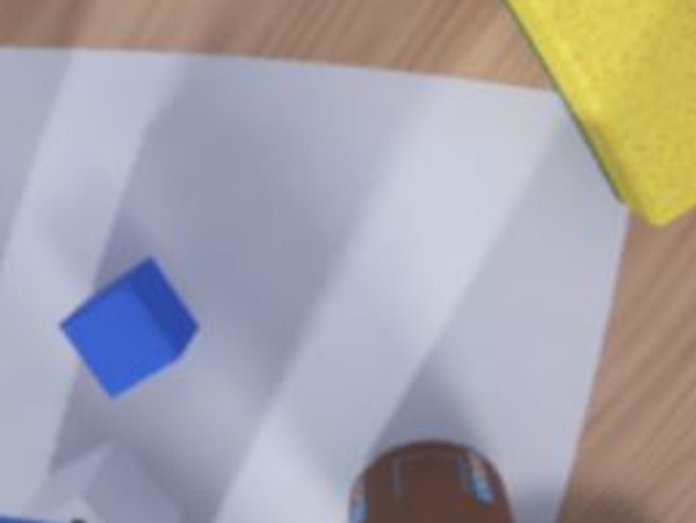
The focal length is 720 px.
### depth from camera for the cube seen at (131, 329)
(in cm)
19.1

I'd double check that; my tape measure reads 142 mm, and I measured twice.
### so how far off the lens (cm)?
14.2

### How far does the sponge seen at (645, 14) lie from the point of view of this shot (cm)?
11.7

